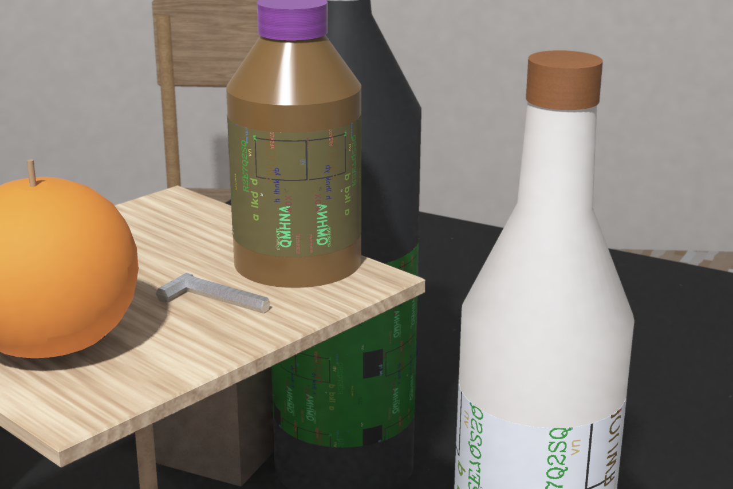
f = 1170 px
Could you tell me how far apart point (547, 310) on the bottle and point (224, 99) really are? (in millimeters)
approx. 2760 mm
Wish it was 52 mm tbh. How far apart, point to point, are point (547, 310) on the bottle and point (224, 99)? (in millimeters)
approx. 2760 mm
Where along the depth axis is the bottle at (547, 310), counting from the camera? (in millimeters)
approx. 484 mm
